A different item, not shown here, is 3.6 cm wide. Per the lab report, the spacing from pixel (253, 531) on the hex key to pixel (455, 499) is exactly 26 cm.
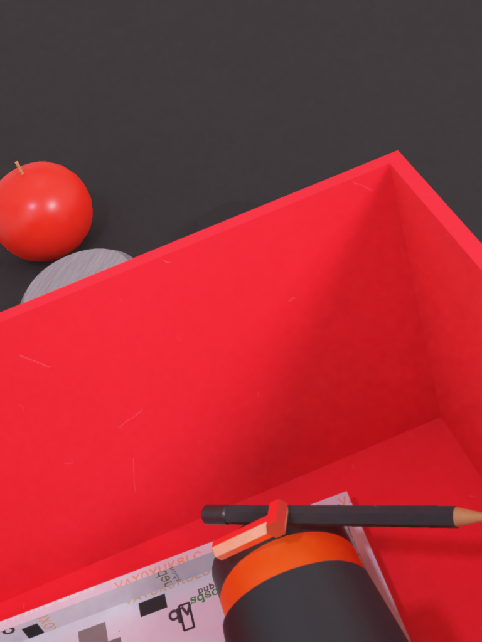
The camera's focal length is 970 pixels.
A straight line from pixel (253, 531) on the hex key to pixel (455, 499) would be 26 cm long.
